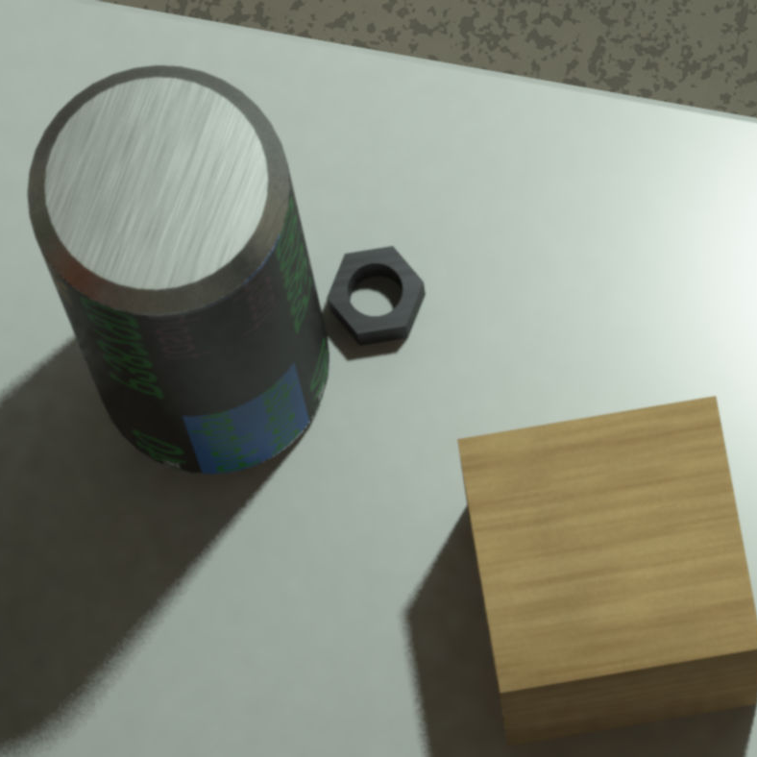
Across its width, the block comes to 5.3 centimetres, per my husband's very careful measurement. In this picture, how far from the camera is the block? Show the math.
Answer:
Real size: about 5.3 cm, as given
Opposite edges: (482, 592), (744, 548)
Apparent size = sqrt((744 - 482)^2 + (592 - 548)^2) = 266 px
Focal length: about 4860 px
Depth = focal length * real size / apparent size = 4860 * 5.3 / 266 = 96.8 cm
